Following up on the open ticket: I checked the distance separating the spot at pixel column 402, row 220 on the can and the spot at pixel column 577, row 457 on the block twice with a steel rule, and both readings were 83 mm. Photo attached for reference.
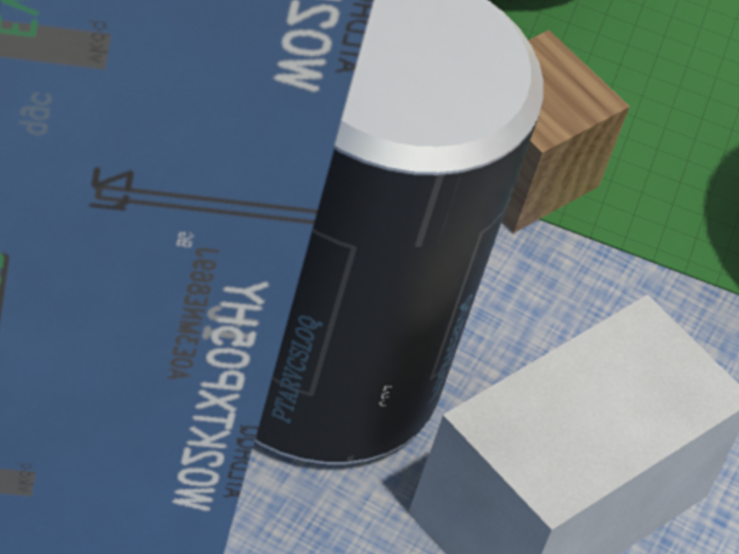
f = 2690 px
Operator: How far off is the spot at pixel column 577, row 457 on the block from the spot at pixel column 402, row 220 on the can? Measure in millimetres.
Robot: 83
